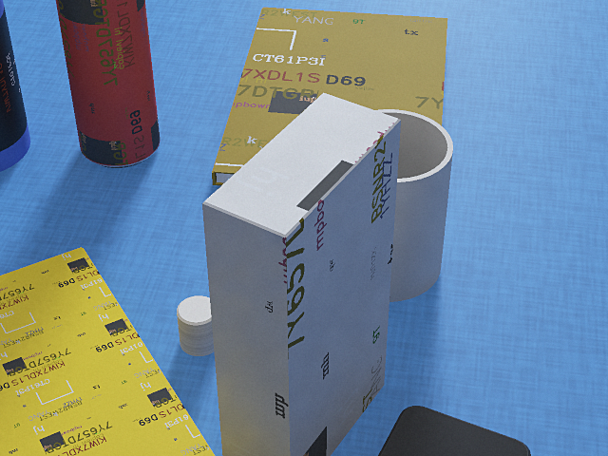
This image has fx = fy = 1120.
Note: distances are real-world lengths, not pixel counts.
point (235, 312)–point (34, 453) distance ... 14.5 cm
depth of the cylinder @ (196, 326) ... 59.2 cm
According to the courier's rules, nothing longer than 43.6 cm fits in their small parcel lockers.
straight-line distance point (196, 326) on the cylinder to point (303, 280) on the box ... 15.5 cm
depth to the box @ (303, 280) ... 45.1 cm
